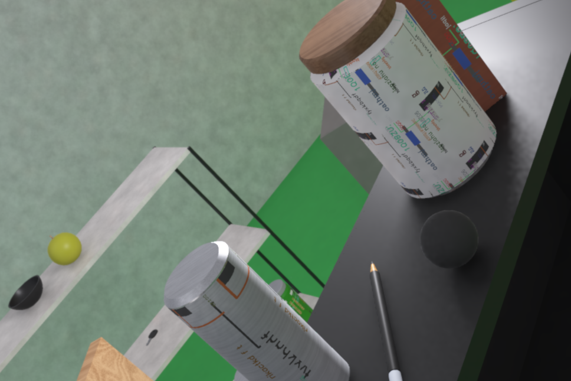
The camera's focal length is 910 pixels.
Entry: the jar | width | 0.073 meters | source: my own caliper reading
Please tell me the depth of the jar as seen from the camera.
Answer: 0.555 meters
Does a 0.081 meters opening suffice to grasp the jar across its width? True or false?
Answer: true
